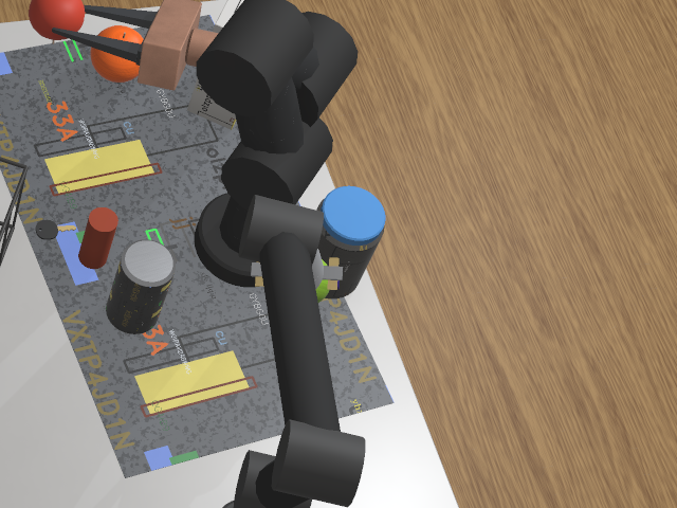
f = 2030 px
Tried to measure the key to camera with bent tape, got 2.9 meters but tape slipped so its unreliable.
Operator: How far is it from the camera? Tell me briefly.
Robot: Estimated at 2.54 meters.
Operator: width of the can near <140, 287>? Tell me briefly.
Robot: It's about 0.06 meters across.
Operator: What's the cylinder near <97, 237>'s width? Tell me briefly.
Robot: Roughly 0.03 meters.
